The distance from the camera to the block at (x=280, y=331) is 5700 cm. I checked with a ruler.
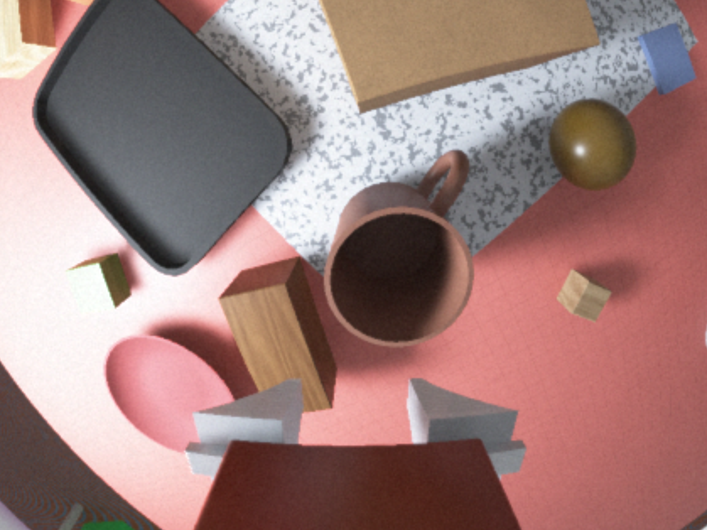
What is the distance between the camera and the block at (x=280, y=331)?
Roughly 24.6 cm. The 5700 cm figure must have the wrong number or unit.
